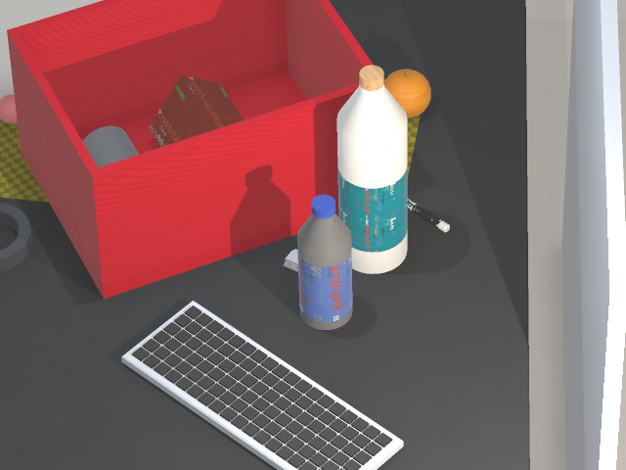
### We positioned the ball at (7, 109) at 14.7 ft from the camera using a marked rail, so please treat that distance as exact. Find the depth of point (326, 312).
13.8 ft

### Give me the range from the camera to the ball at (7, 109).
14.7 ft

